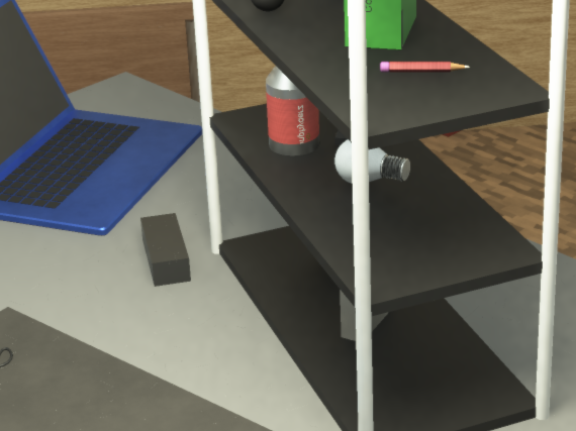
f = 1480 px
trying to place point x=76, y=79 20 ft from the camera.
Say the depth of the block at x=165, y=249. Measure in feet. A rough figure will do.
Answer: Its depth is about 6 ft.
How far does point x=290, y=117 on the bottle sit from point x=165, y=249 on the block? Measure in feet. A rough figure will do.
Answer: About 1 ft apart.
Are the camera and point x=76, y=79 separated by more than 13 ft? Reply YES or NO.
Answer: NO
